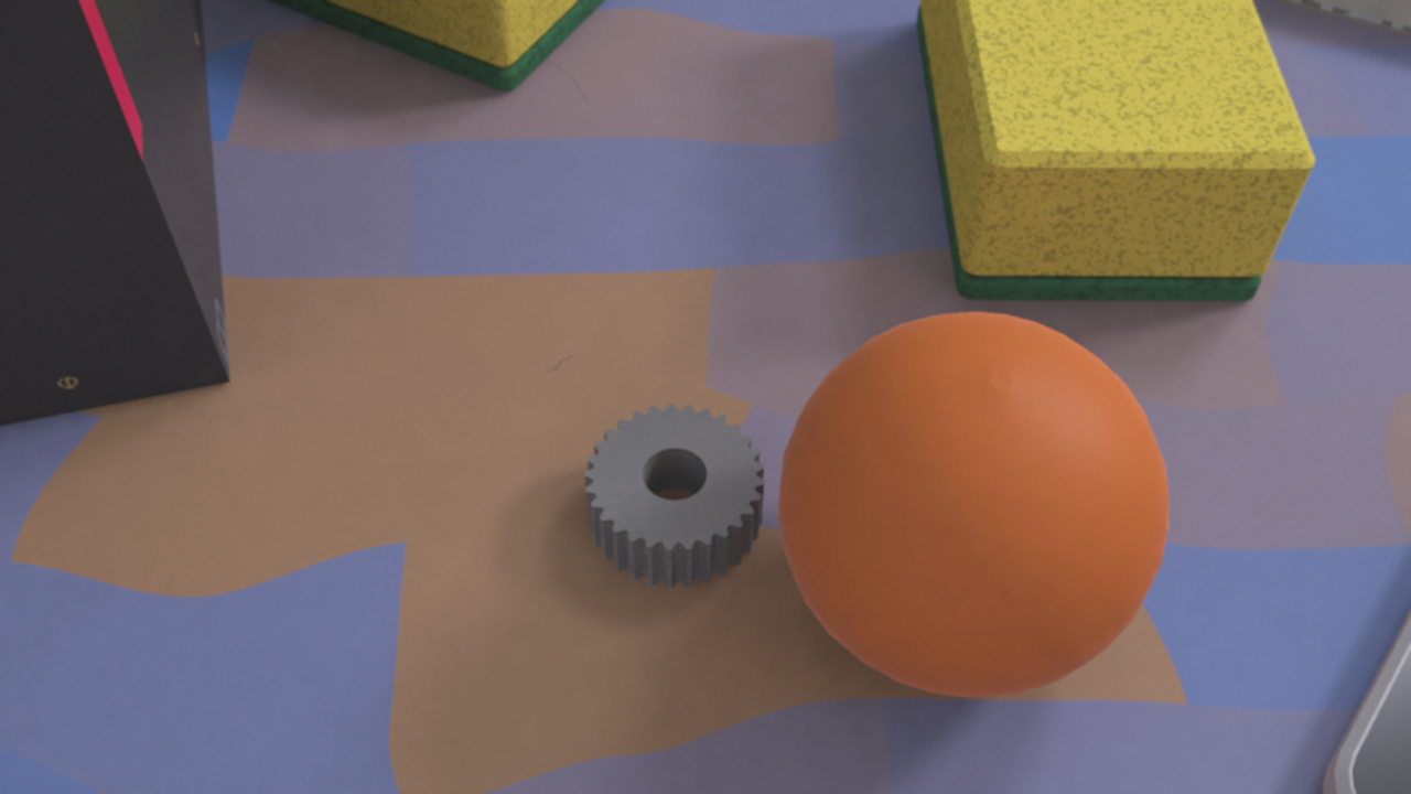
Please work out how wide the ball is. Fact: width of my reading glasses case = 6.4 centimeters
Looks like 5.3 centimeters.
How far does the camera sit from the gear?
About 22.9 centimeters.
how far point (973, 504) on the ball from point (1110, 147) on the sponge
Estimated: 9.4 centimeters.
